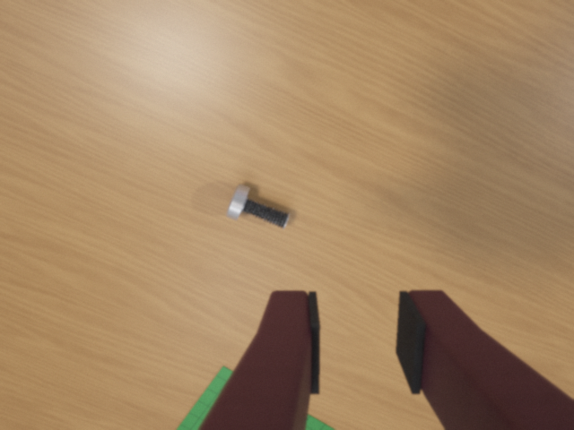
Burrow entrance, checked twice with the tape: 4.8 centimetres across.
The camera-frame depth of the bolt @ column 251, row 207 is 27.2 centimetres.
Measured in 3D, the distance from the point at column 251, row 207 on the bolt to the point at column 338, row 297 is 9.2 centimetres.
